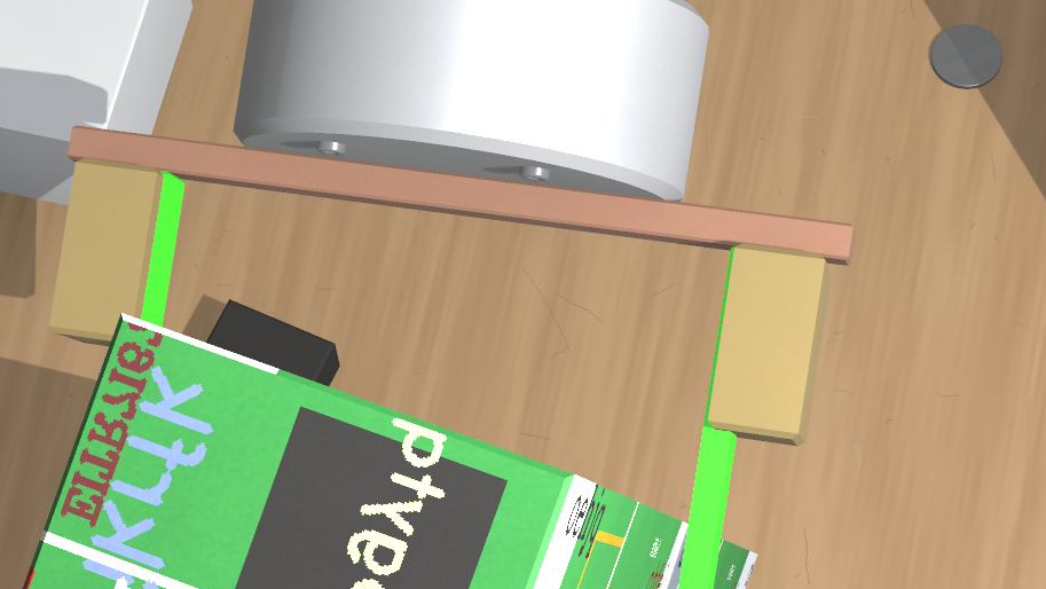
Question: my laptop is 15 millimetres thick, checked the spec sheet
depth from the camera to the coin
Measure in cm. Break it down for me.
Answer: Actual size ≈ 1.9 cm
Edge pixels: (930, 56), (1001, 56)
Size in pixels = 1001 - 930 = 71 px
Focal length ≈ 3080 px
Depth = focal length · actual size / size in pixels = 3080 · 1.9 / 71 = 82.4 cm
